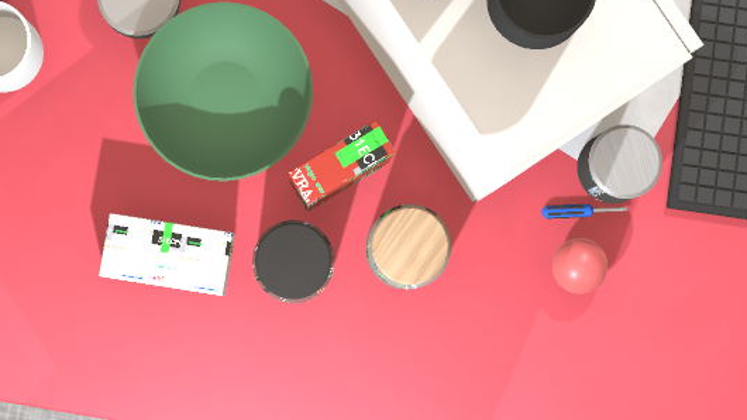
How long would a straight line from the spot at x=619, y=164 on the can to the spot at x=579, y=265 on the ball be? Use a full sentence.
The Euclidean distance from the spot at x=619, y=164 on the can to the spot at x=579, y=265 on the ball measures 0.12m.
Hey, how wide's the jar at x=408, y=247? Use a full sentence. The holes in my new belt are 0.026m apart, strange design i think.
The span of the jar at x=408, y=247 from edge to edge is 0.08m.
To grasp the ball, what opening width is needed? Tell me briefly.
The width across the ball works out to 0.05m.
